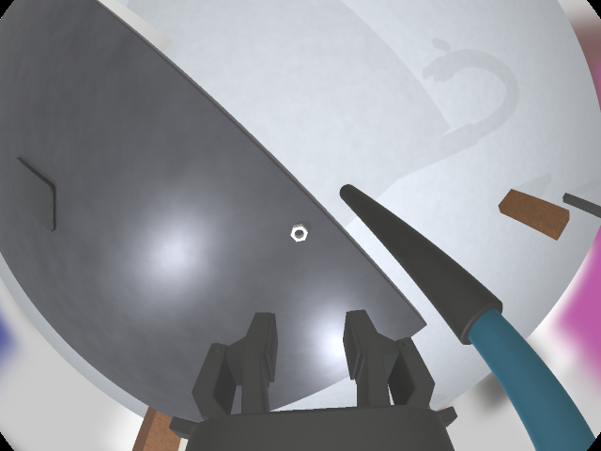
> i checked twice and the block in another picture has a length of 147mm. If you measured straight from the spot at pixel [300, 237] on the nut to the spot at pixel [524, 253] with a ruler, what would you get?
2390mm
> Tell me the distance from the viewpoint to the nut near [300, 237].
197mm
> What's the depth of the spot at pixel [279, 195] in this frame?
188mm
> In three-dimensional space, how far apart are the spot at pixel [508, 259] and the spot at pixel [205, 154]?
2249mm
